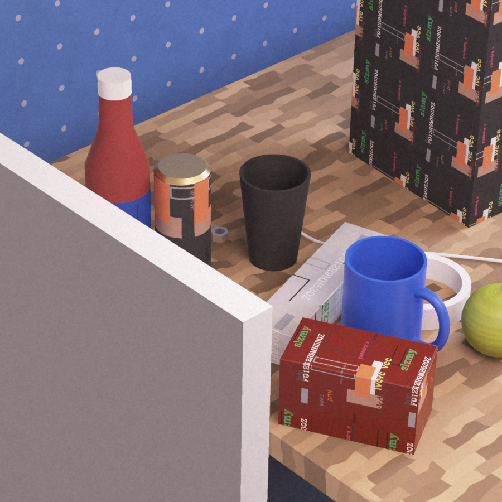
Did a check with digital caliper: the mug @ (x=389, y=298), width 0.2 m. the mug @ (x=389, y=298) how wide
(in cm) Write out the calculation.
Actual size = 20.0 cm, as given
So the width is 20.0 cm.
